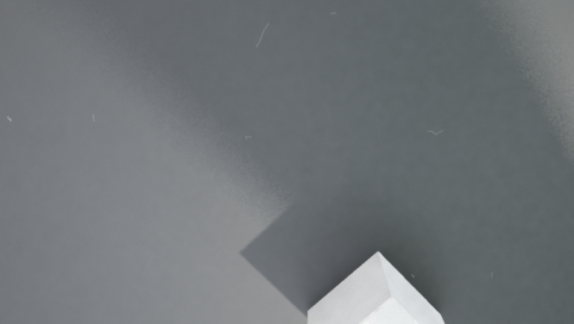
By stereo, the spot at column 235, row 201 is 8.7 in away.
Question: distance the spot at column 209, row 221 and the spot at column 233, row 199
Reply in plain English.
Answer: It comes to 0.5 in.

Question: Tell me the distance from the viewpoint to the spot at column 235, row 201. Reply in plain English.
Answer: According to the information above, 8.7 in.

